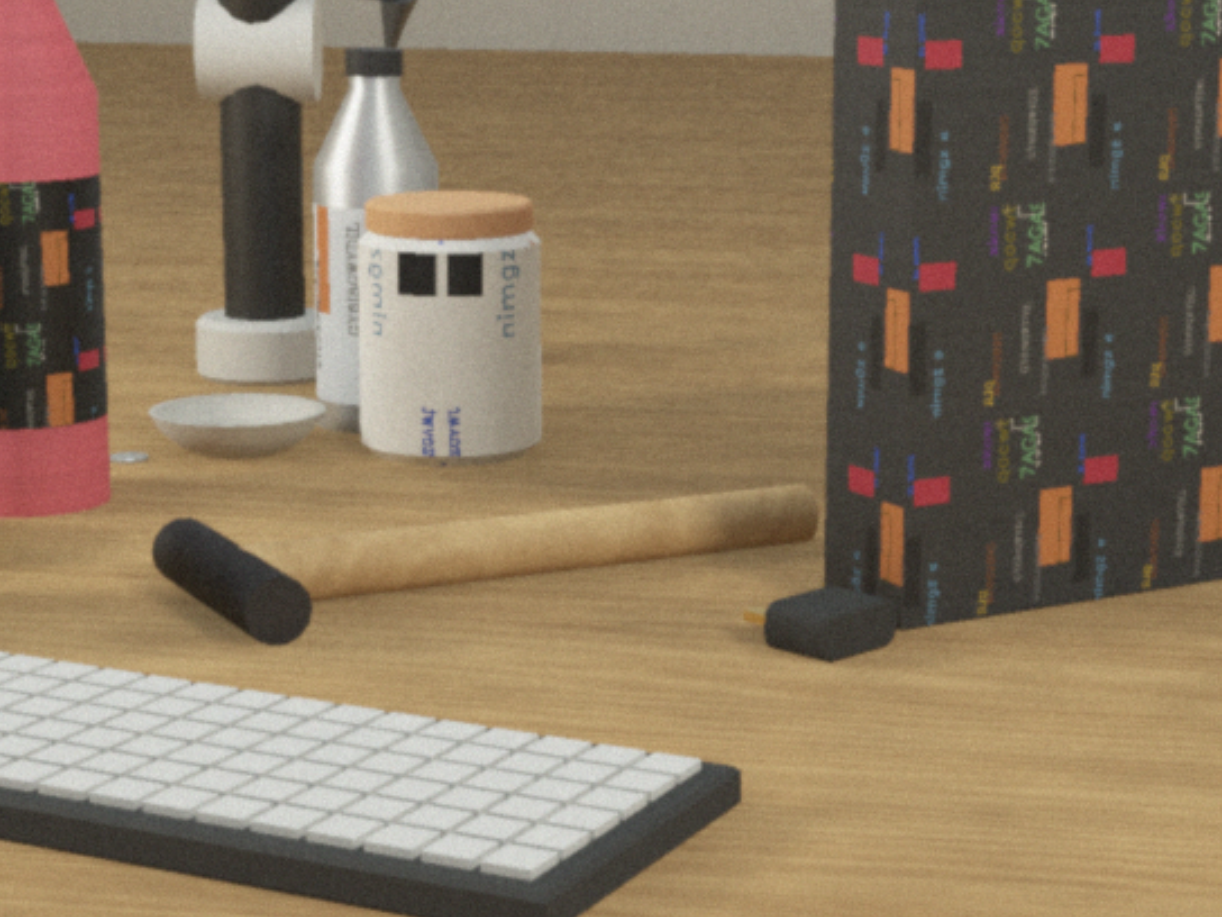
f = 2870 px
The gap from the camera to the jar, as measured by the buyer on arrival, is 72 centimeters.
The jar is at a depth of 72 centimeters.
